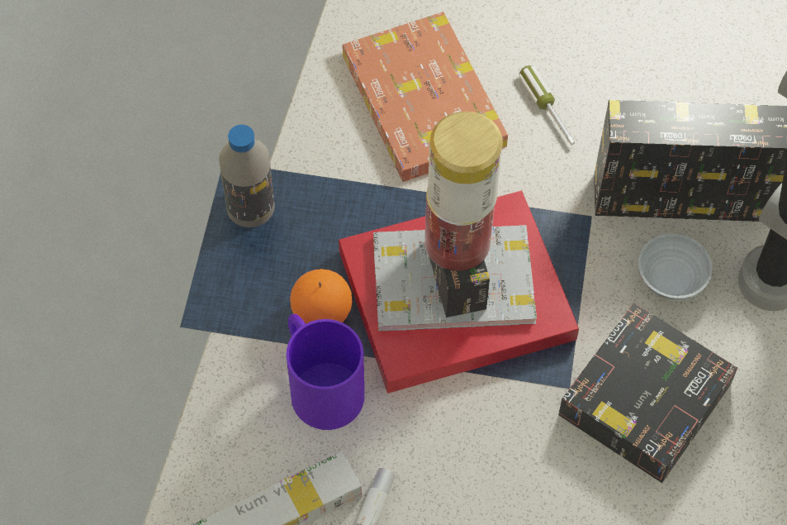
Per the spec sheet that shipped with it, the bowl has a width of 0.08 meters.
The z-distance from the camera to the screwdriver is 2.05 meters.
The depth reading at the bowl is 1.94 meters.
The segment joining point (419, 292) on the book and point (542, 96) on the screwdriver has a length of 0.31 meters.
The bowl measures 0.08 meters across.
